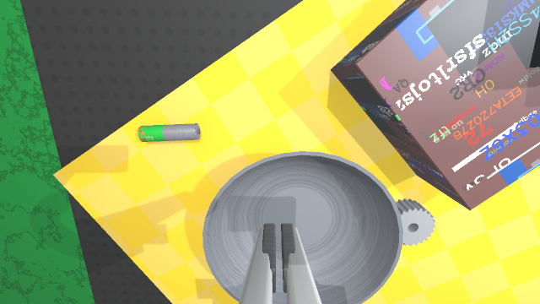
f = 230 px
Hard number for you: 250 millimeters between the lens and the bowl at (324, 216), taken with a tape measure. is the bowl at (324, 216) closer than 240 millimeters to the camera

No.

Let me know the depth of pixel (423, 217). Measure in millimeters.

Around 229 millimeters.

